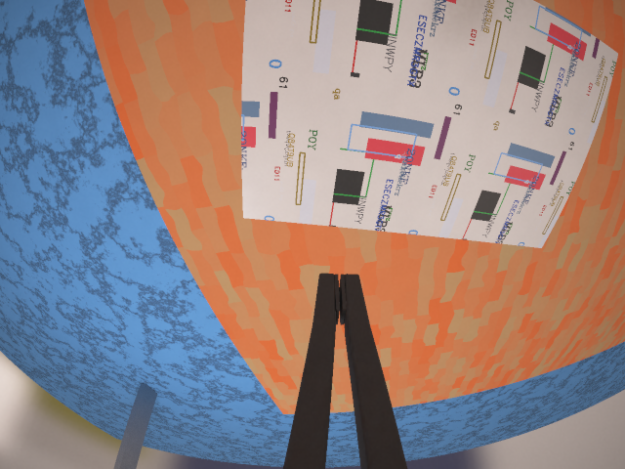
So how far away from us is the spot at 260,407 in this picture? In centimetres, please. Looks like 196 cm.
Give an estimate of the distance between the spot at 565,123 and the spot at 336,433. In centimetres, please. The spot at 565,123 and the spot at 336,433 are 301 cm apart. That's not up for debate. 301 cm
